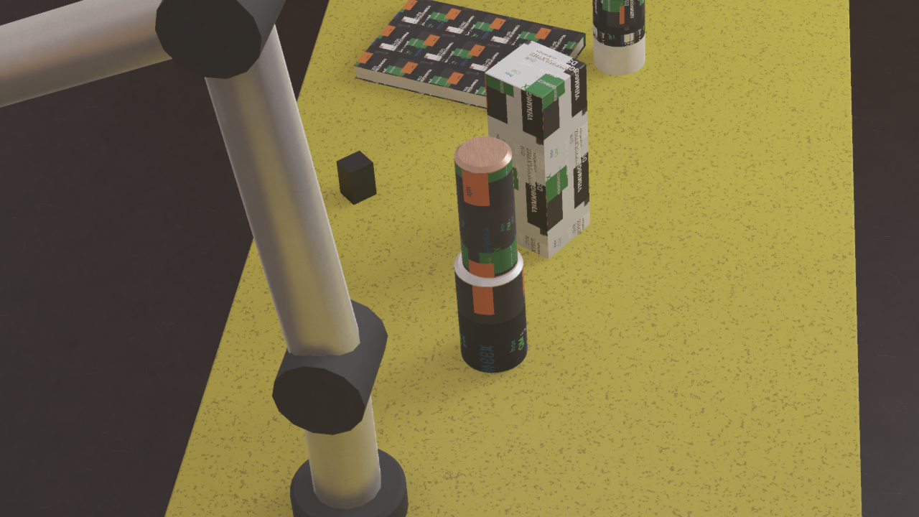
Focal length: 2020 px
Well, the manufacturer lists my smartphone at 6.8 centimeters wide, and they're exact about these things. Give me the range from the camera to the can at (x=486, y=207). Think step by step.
Physical size ≈ 5.1 cm
Edge pixels: (458, 209), (514, 205)
Size in pixels = √((514 - 458)² + (209 - 205)²) = 56 px
Distance = focal length · physical size / size in pixels = 2020 · 5.1 / 56 = 184.0 cm
